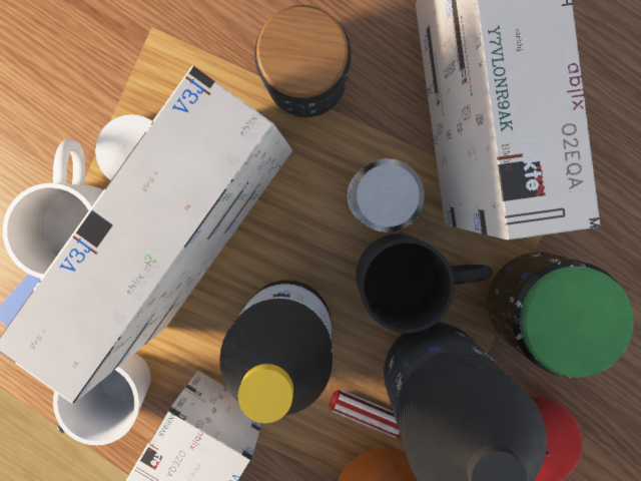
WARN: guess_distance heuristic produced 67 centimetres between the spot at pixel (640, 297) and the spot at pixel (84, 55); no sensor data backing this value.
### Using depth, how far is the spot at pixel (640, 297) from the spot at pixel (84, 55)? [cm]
52.2

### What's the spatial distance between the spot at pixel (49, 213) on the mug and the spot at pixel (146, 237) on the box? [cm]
33.2

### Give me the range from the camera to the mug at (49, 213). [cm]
82

